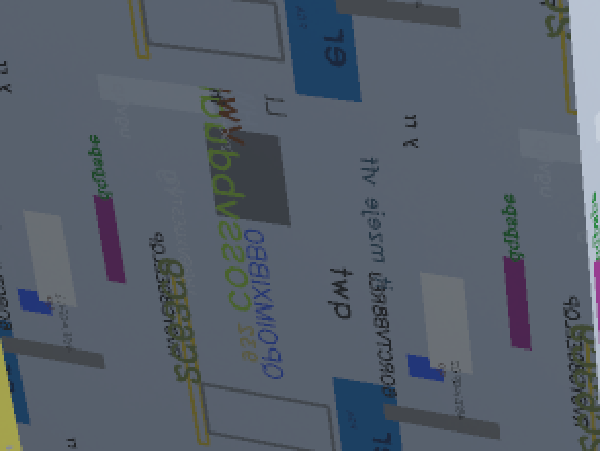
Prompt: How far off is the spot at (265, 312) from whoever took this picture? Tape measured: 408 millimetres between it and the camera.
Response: 408 millimetres.

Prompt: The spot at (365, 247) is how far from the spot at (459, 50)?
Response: Approximately 36 millimetres.

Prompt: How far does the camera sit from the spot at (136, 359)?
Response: Approximately 424 millimetres.

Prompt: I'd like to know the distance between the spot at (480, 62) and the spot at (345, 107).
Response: Approximately 23 millimetres.

